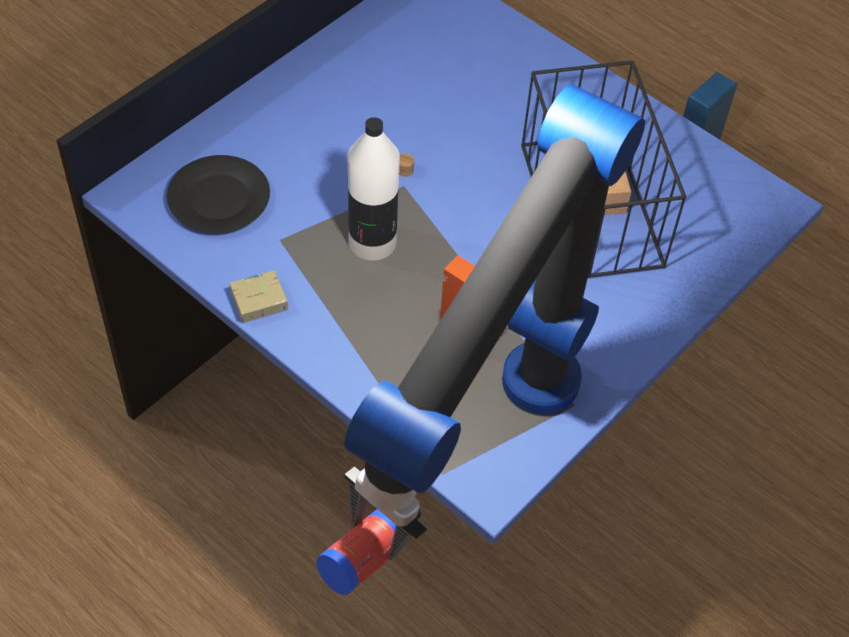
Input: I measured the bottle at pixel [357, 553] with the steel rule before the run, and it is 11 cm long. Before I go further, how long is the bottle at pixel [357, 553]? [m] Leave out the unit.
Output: 0.11
